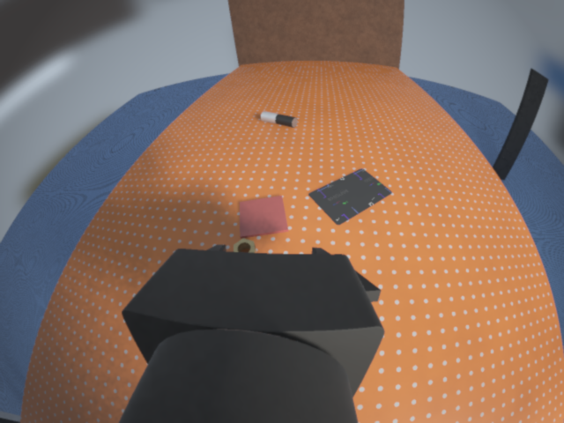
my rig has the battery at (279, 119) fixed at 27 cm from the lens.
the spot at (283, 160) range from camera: 22.6 cm
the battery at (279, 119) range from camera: 27 cm
